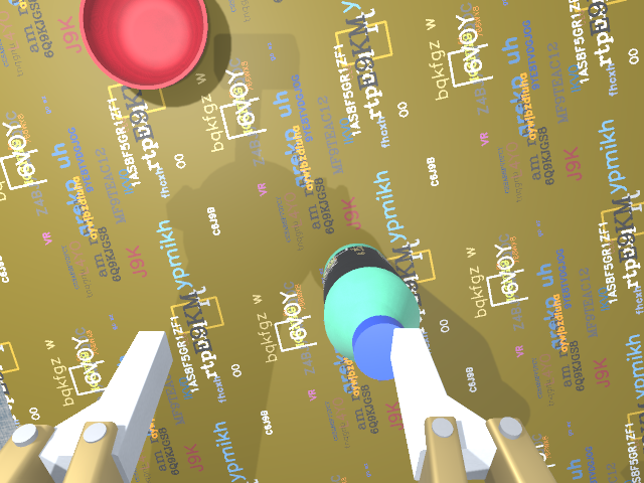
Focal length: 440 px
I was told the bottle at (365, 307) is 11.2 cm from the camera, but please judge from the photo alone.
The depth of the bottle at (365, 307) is 24.3 cm.
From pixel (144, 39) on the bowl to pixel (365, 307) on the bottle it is 28.1 cm.
